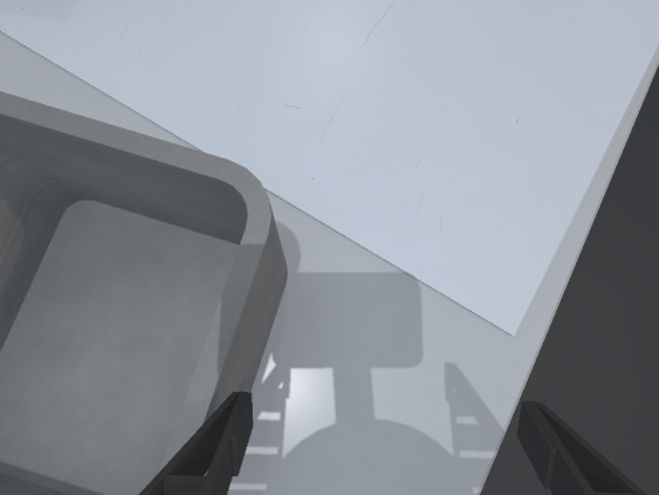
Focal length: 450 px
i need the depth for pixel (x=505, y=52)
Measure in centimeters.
22.8 centimetres
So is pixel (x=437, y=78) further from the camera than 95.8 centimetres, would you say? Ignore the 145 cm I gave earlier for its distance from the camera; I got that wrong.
No
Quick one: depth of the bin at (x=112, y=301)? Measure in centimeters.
19.1 centimetres
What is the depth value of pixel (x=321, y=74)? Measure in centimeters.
22.1 centimetres
